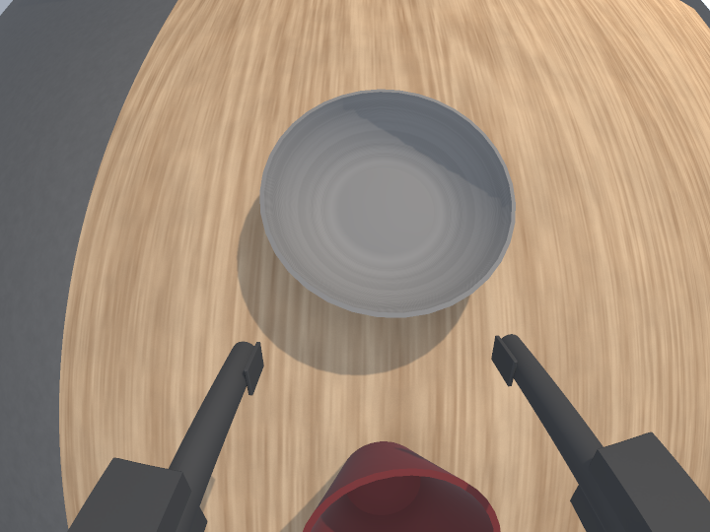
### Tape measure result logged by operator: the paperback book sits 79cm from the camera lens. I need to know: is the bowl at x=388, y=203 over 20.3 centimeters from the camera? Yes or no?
yes

